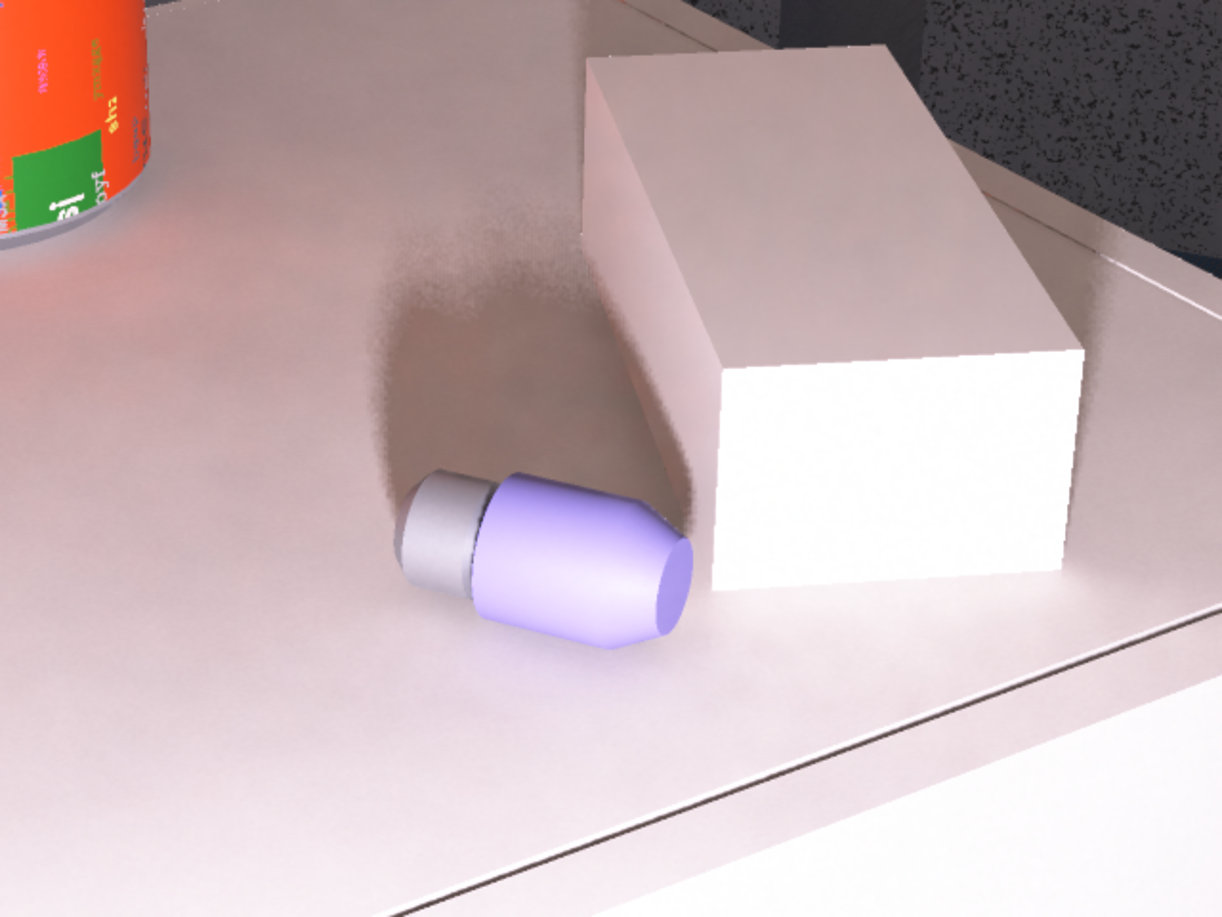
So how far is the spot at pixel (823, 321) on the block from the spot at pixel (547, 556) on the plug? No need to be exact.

0.05 m

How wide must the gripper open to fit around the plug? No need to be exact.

0.02 m

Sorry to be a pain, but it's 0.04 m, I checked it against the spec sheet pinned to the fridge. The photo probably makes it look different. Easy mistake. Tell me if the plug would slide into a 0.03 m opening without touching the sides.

No

